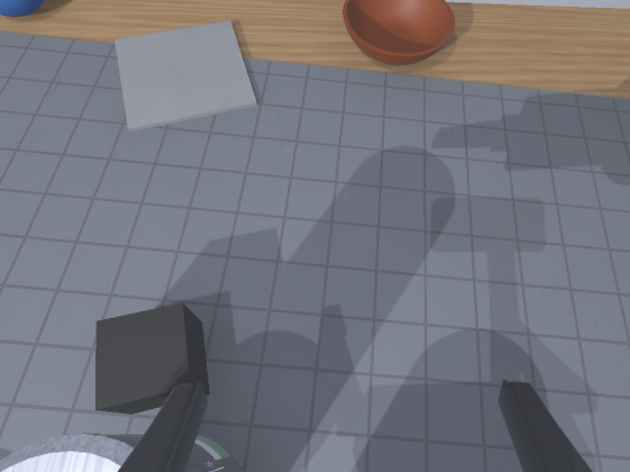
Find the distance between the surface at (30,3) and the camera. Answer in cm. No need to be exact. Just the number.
34

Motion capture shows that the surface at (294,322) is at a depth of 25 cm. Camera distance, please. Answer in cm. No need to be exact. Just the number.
25

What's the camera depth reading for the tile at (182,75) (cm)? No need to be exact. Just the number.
33

